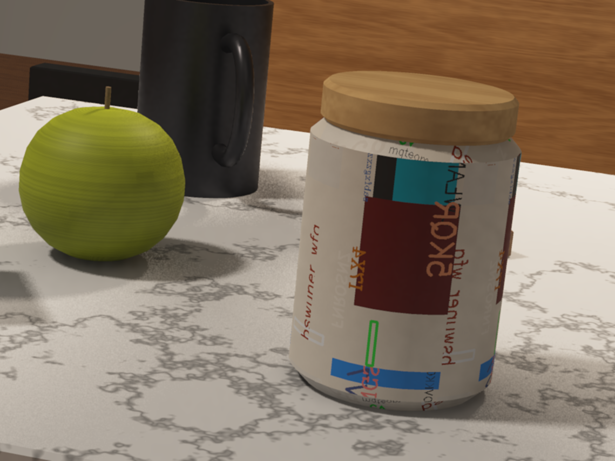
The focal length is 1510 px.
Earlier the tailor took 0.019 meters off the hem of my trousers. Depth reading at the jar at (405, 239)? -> 0.538 meters
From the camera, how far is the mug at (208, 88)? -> 0.844 meters
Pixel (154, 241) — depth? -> 0.705 meters
